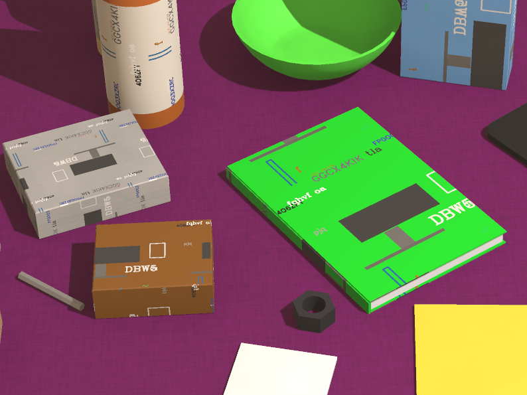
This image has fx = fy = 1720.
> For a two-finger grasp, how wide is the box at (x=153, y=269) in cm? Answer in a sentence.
That'd be about 8.2cm.
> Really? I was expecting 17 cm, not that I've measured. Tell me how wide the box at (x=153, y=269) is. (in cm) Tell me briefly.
About 8.2cm across.
